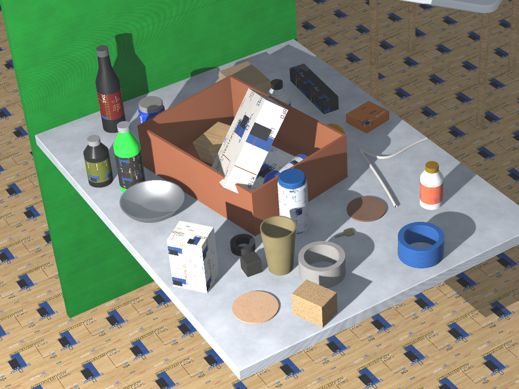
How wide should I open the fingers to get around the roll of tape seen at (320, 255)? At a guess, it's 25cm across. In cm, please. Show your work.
Depth ≈ 259.9 cm
Opposite edges: (298, 264), (345, 264)
Apparent span = 345 − 298 = 47 px
Focal length ≈ 1230 px
Physical span = depth × apparent span / focal length = 259.9 × 47 / 1230 = 9.9 cm
